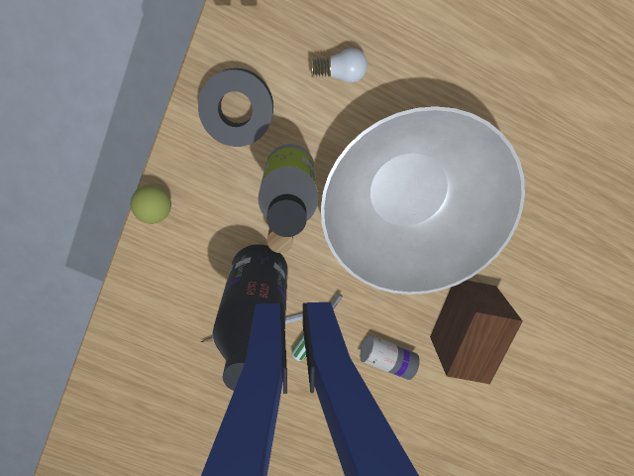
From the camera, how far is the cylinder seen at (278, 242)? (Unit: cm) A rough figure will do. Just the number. 44
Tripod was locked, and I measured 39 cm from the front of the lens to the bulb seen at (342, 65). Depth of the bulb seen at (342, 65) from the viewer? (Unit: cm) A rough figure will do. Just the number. 39
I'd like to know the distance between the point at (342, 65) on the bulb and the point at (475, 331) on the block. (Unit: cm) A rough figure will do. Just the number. 29
